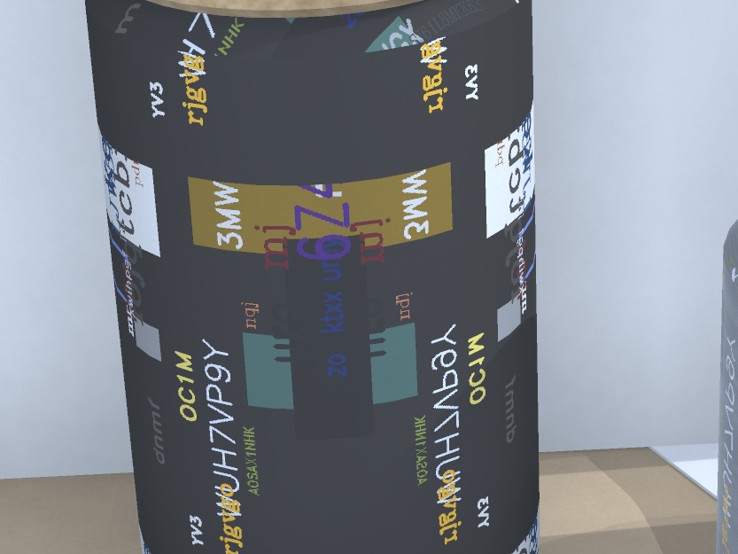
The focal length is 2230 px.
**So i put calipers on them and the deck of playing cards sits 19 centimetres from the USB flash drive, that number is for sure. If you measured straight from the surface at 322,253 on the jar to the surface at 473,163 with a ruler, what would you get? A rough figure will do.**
3 centimetres.

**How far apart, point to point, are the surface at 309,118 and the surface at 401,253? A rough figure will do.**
3 centimetres.

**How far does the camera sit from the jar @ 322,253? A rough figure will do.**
37 centimetres.

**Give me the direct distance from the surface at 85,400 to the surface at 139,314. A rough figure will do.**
8 centimetres.

